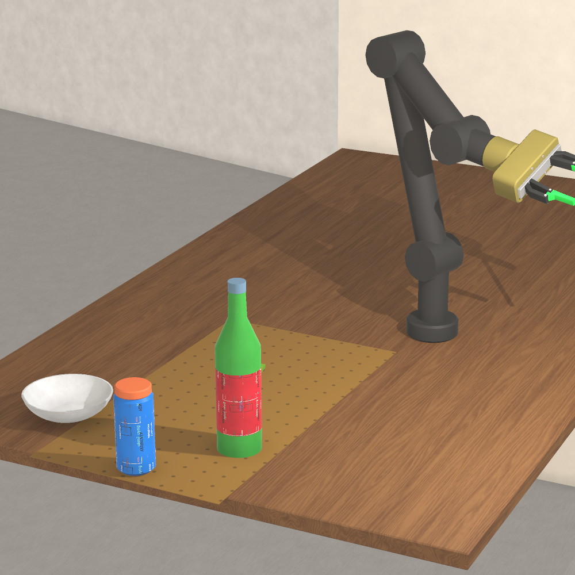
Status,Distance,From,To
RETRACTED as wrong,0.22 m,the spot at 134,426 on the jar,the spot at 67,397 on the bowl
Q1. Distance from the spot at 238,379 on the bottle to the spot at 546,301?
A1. 0.95 m

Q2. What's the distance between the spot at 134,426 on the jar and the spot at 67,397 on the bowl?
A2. 0.34 m

